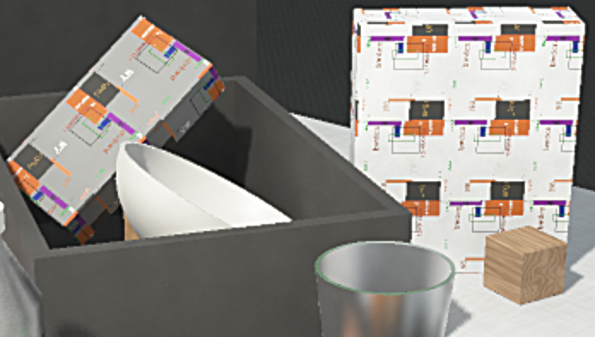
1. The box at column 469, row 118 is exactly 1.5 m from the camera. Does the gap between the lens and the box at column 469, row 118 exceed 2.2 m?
nope
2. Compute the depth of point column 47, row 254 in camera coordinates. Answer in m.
about 1.18 m
